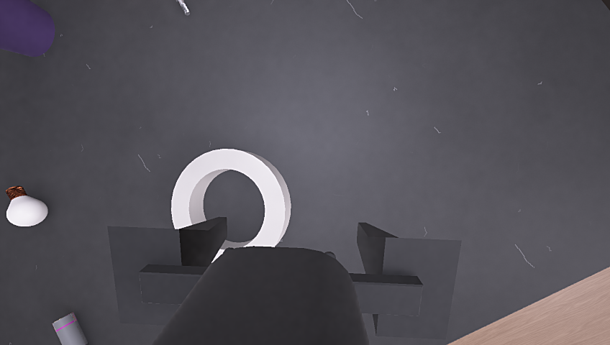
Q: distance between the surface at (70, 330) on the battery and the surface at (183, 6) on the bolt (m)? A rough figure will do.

0.37

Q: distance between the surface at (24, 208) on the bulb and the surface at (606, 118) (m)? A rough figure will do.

0.56

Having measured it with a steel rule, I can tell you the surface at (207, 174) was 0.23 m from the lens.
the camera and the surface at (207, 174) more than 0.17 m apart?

Yes.

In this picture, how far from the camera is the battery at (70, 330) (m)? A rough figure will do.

0.27

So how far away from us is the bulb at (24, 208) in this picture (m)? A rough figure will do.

0.26

